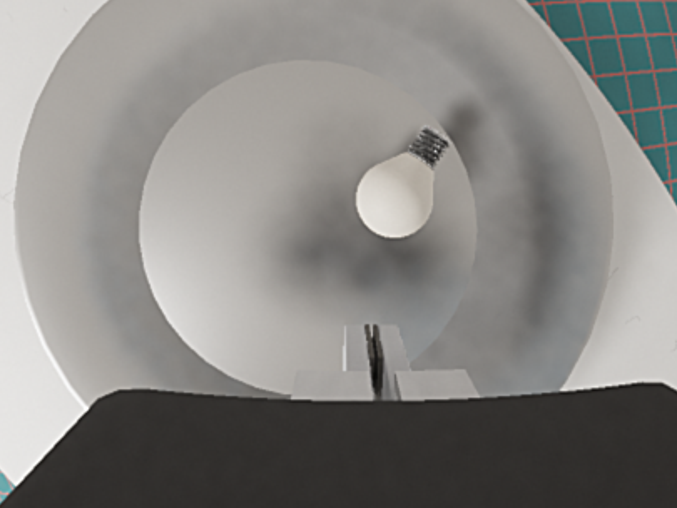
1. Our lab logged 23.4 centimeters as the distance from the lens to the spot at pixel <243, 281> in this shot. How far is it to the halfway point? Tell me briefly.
Going by the figure you gave, it's 11.7 centimeters.
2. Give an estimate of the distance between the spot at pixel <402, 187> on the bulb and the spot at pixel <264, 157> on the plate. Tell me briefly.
Straight line: 7 centimeters.
